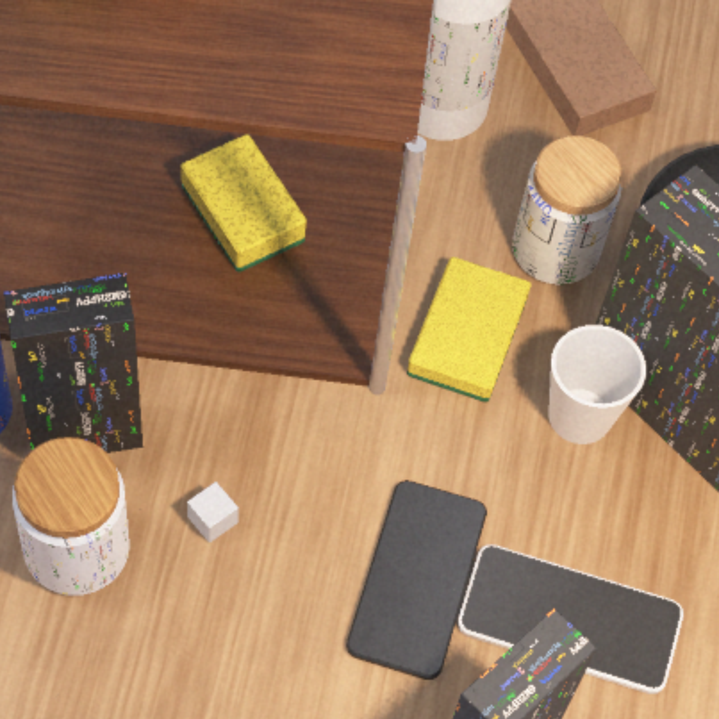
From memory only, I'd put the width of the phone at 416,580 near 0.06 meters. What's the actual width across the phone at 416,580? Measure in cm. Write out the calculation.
Depth ≈ 142.0 cm
Opposite edges: (371, 566), (463, 593)
Size in the image = √((463 − 371)² + (593 − 566)²) = 96 px
Focal length ≈ 1950 px
True size = depth × size in the image ÷ focal length = 142.0 × 96 ÷ 1950 = 7.0 cm
